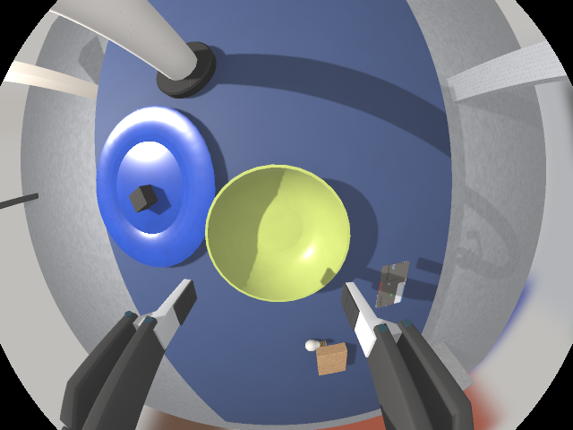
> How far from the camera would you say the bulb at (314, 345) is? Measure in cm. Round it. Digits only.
28
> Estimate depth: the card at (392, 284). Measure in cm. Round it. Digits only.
28
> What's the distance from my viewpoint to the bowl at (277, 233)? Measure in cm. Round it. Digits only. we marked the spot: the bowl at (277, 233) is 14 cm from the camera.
14
